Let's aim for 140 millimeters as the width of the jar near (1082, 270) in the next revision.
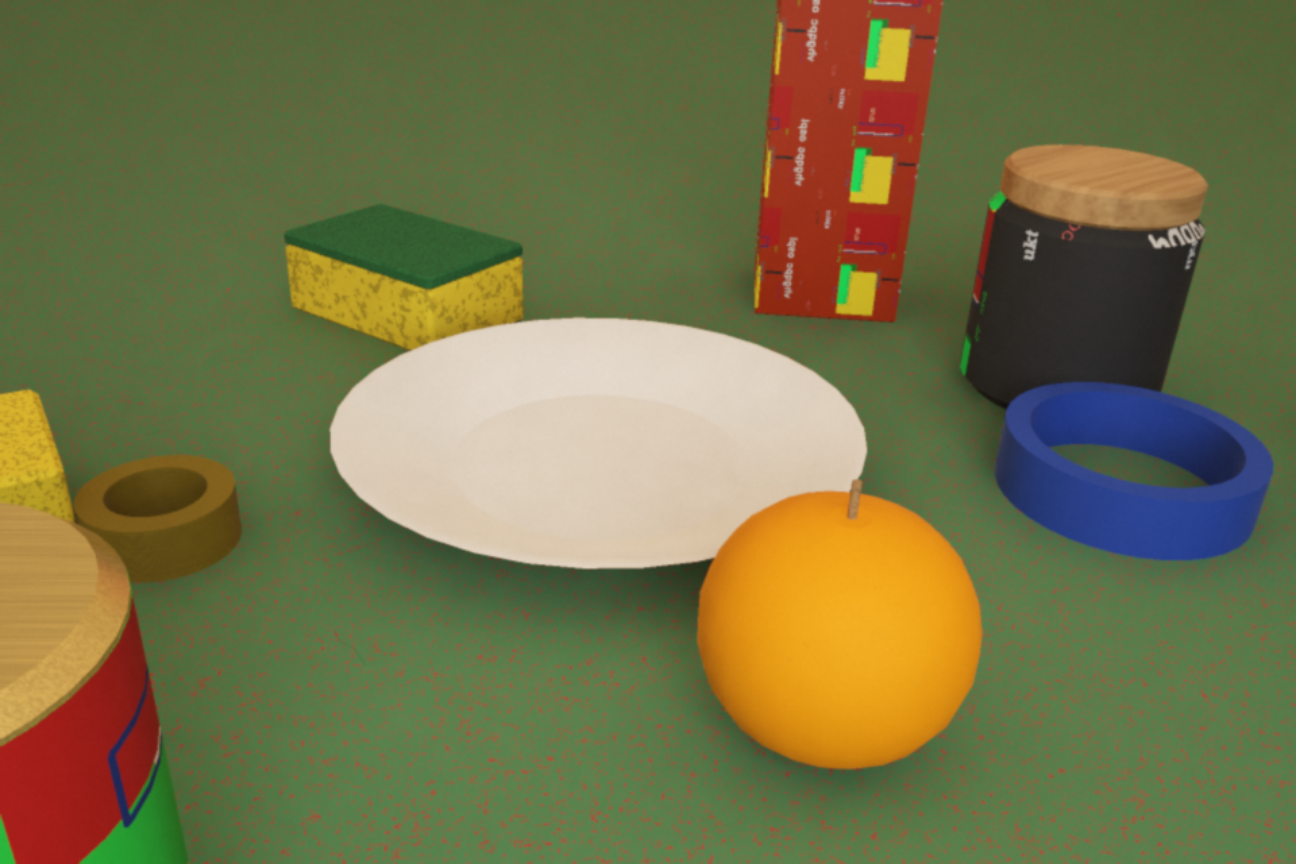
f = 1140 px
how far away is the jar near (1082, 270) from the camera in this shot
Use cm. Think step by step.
Actual span ≈ 8.4 cm
Edge pixels: (977, 263), (1186, 301)
Span in pixels = √((1186 - 977)² + (301 - 263)²) = 212 px
Distance = focal length × actual span / span in pixels = 1140 × 8.4 / 212 = 45.2 cm
